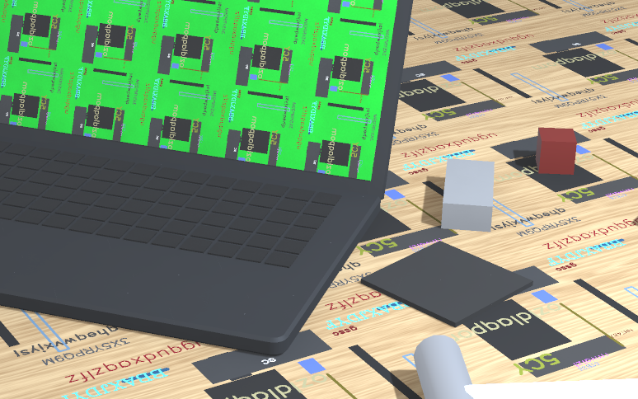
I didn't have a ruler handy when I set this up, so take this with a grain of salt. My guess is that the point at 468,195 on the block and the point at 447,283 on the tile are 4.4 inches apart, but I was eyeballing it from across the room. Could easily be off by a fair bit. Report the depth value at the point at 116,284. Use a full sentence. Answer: The depth at the point at 116,284 is 38 inches.
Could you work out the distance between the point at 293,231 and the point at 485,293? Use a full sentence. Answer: The distance from the point at 293,231 to the point at 485,293 is 5.3 inches.
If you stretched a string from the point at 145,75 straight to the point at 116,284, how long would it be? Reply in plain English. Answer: Straight-line distance, the point at 145,75 to the point at 116,284: 8.6 inches.
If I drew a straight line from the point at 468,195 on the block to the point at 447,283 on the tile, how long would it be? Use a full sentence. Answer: The point at 468,195 on the block and the point at 447,283 on the tile are 3.9 inches apart.
